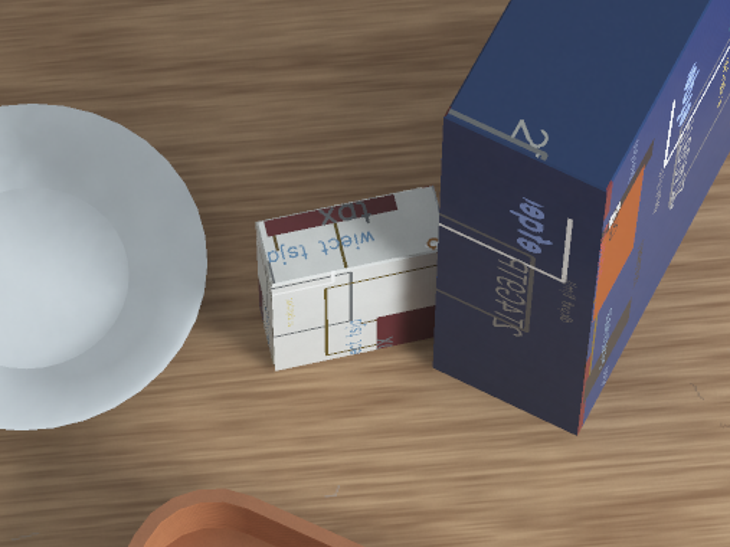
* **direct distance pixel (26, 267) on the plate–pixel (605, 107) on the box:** 0.31 meters
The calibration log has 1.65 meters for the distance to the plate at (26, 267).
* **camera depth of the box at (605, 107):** 1.45 meters
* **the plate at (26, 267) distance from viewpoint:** 1.65 meters
